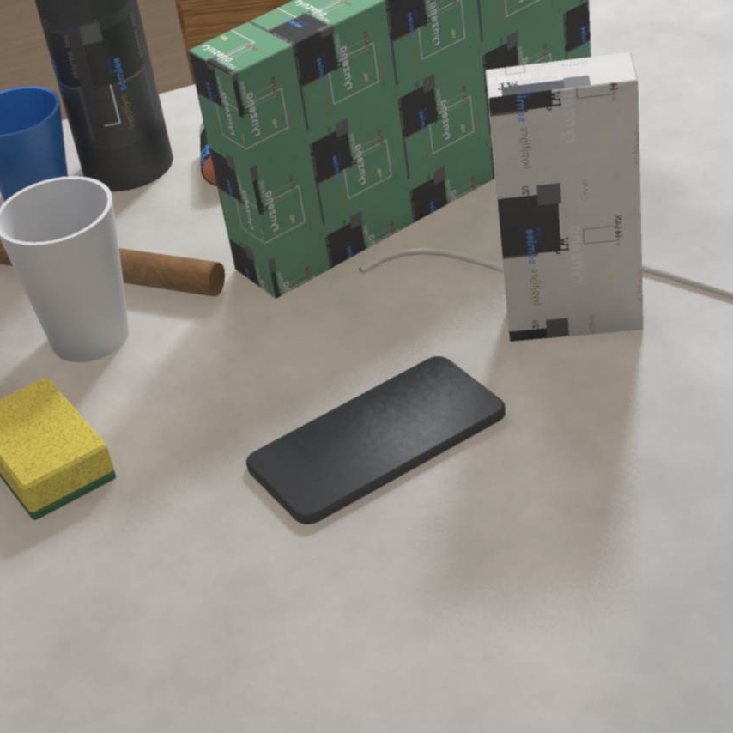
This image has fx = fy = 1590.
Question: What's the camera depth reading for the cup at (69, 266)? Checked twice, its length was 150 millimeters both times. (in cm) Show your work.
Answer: Actual size = 15.0 cm (your figure)
Opposite edges: (39, 182), (118, 349)
Size in pixels = sqrt((118 - 39)^2 + (349 - 182)^2) = 185 px
Depth = focal length * actual size / size in pixels = 1590 * 15.0 / 185 = 128.9 cm
